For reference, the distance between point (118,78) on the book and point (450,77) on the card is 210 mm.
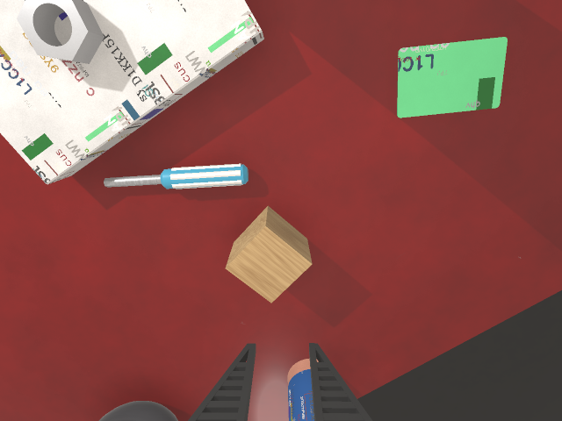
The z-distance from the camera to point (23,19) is 163 mm.
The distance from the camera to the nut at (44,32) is 170 mm.
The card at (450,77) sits 211 mm from the camera.
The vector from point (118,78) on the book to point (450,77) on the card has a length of 210 mm.
